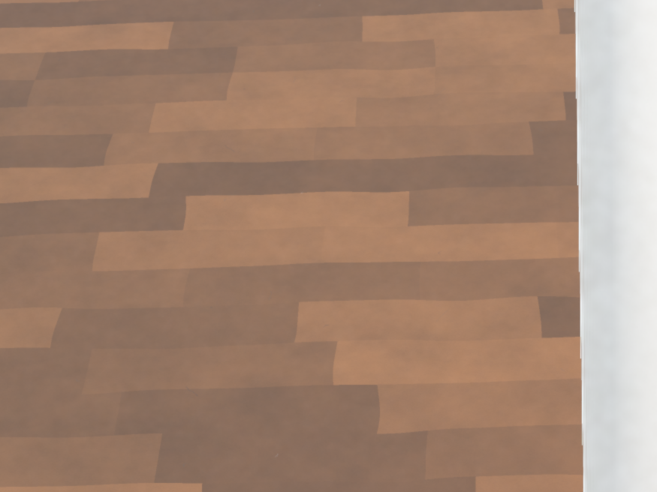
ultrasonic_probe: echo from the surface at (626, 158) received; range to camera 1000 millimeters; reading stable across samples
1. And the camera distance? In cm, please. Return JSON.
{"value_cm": 100}
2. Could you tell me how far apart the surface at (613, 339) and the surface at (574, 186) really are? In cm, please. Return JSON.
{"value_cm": 96.5}
